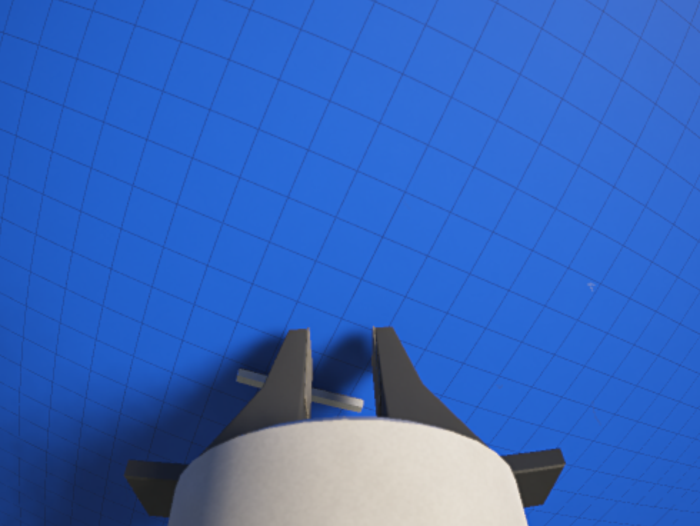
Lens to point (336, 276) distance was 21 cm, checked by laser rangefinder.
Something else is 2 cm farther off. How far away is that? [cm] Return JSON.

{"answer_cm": 23}

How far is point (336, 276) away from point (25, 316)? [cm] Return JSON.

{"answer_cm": 15.9}

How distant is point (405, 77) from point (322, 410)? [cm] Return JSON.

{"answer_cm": 15.6}

